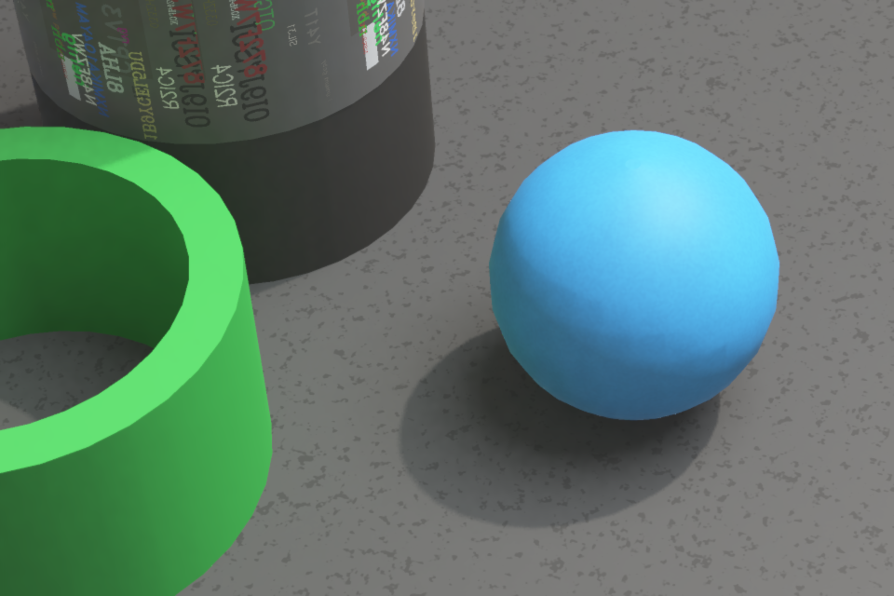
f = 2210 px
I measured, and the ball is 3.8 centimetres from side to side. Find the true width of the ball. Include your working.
Actual span ~ 3.8 cm (given)
So the width is 3.8 cm.
